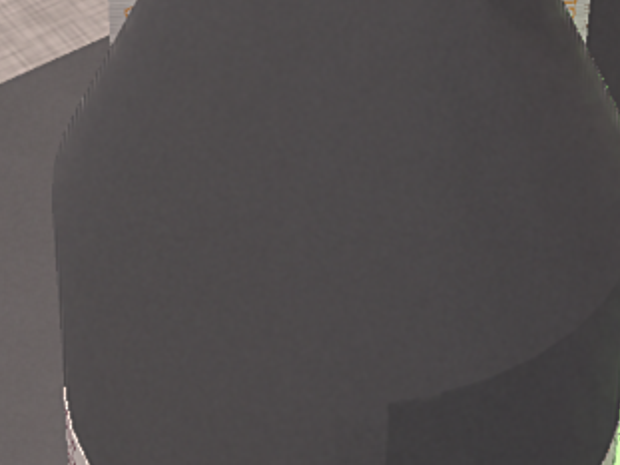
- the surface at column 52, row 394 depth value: 643 millimeters
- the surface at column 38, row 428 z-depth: 636 millimeters
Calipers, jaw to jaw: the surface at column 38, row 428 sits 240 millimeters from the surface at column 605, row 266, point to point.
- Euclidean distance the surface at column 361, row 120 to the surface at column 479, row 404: 39 millimeters
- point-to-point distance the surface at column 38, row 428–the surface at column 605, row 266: 240 millimeters
